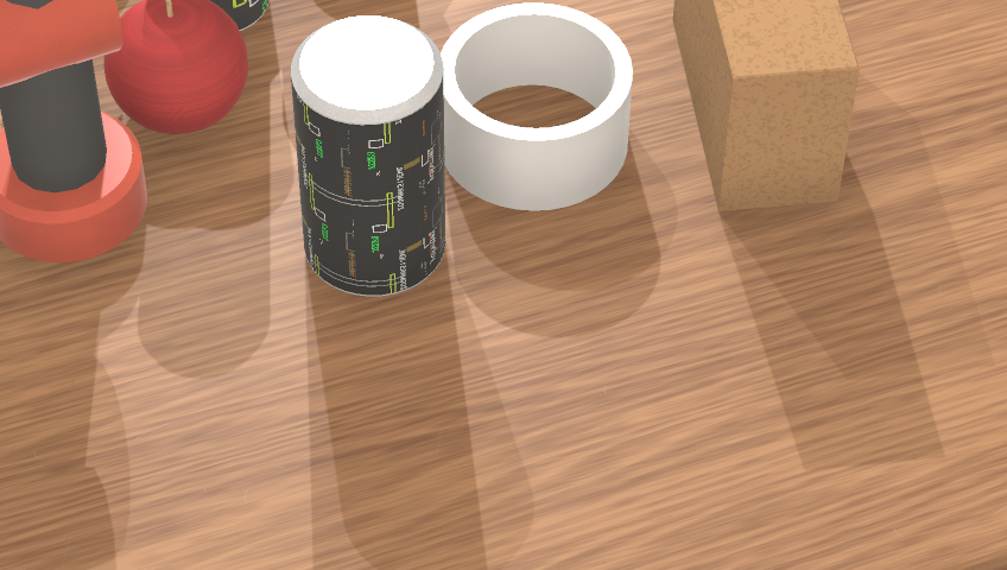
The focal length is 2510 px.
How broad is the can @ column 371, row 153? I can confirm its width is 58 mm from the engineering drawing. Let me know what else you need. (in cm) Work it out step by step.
Physical size ≈ 5.8 cm, as given
There's nothing to calculate: the width is 5.8 cm.
